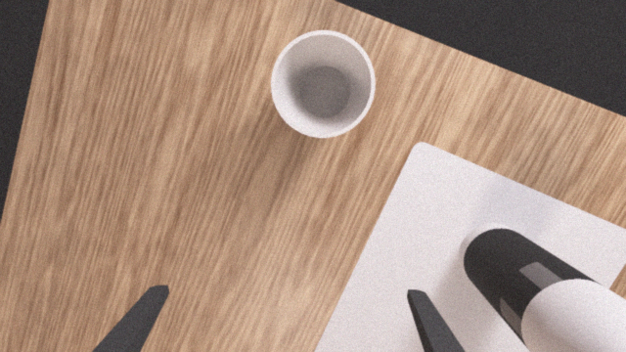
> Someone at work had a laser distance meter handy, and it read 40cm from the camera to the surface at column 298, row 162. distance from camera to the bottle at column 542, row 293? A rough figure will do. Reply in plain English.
That's 26cm.
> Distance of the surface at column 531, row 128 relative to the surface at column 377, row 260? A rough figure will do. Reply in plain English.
I get 23cm.
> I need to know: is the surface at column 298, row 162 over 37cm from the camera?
Yep
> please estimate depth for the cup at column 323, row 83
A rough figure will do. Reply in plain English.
38cm from the camera.
